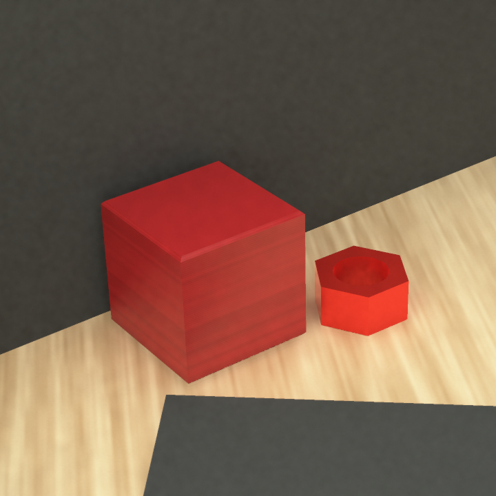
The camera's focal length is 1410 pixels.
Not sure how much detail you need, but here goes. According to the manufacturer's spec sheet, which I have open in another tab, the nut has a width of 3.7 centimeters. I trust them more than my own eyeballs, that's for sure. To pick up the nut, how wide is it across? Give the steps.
Actual size = 3.7 cm, as given
So the width is 3.7 cm.
